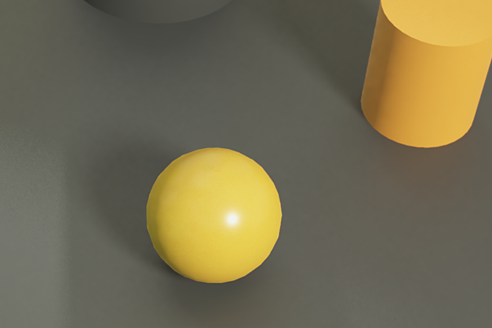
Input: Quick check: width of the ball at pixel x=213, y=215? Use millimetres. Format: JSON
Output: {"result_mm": 42}
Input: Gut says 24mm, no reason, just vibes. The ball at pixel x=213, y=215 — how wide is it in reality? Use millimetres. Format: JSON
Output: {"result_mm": 42}
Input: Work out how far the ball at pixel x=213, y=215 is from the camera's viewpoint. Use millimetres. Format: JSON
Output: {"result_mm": 381}
